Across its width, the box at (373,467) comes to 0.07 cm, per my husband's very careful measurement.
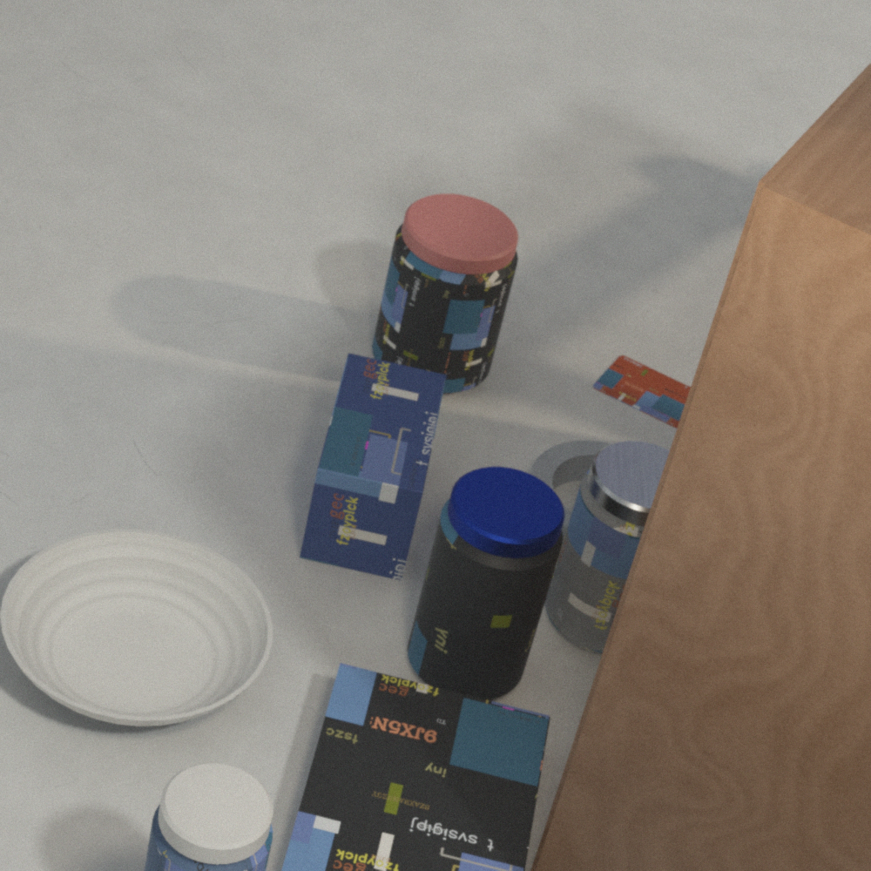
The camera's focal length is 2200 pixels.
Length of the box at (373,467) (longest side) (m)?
0.15m end to end.
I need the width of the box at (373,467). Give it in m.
That 0.07 cm doesn't fit this picture. I'd estimate 0.07m.
